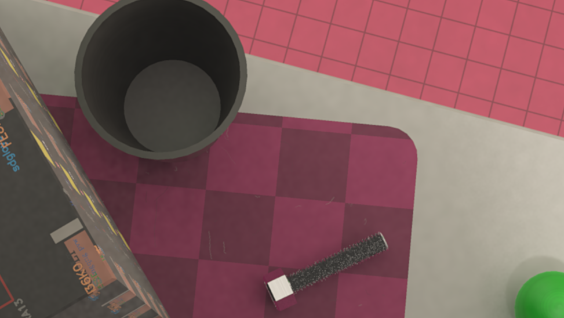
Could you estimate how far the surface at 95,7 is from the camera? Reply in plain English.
The camera sees the surface at 95,7 at a depth of 1707 mm.
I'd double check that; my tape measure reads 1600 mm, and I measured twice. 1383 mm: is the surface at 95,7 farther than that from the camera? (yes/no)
Yes.
